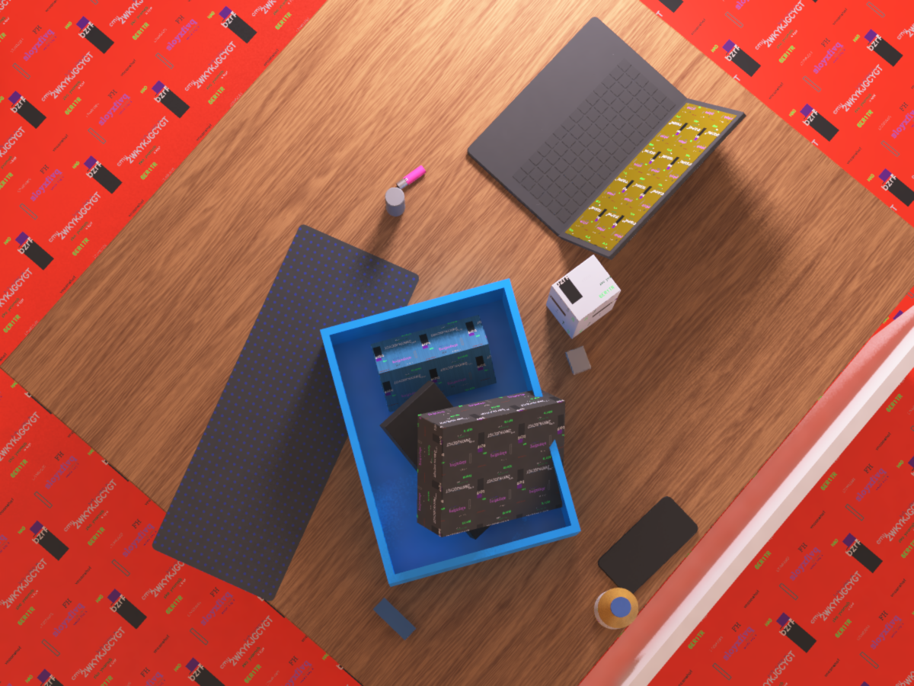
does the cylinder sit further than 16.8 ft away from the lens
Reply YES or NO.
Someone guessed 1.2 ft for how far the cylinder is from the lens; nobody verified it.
NO
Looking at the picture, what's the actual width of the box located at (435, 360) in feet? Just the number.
0.3
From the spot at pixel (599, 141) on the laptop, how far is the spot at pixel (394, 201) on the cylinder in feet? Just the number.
1.1
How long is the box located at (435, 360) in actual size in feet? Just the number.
0.6
